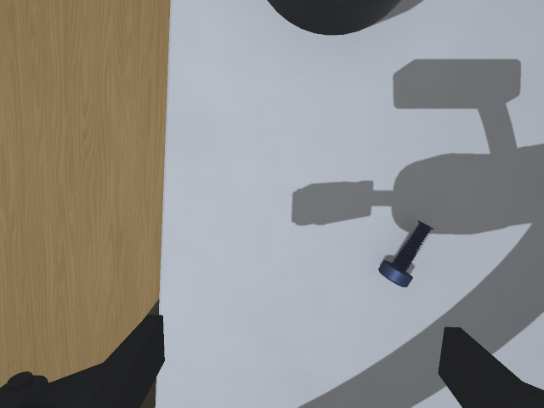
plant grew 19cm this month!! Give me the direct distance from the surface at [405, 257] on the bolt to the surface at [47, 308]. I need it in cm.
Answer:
138.6
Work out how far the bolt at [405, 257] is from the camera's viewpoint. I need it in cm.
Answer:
22.4
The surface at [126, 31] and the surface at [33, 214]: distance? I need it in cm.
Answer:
71.4
